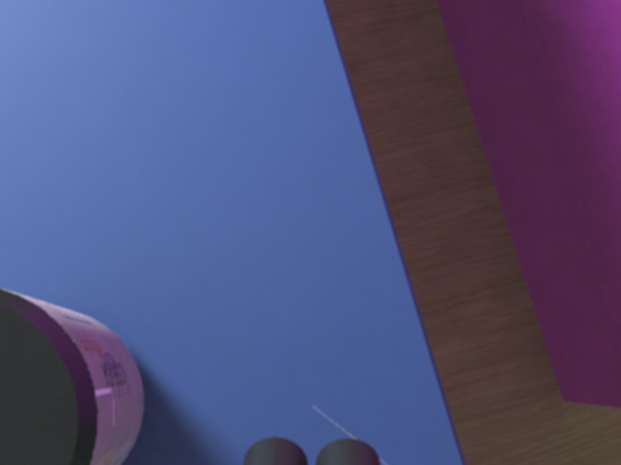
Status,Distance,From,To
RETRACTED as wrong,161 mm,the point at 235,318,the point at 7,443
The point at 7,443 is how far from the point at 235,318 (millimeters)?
130 mm
